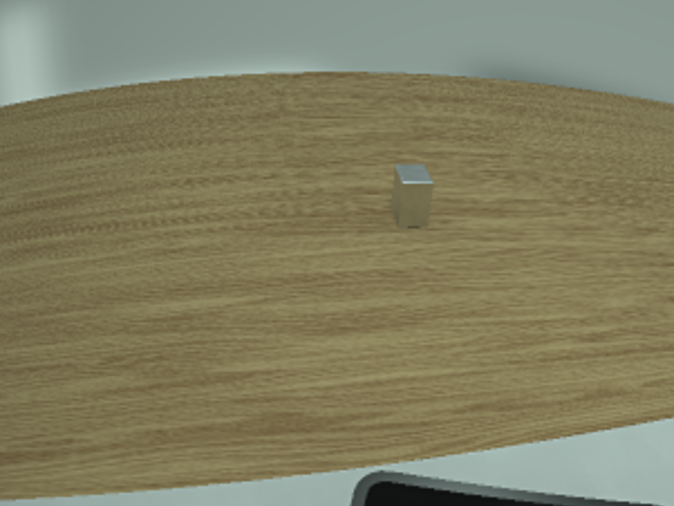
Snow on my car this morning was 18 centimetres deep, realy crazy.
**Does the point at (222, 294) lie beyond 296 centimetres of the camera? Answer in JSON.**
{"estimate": false}

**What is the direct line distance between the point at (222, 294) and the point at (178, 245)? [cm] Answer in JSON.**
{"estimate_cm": 41}

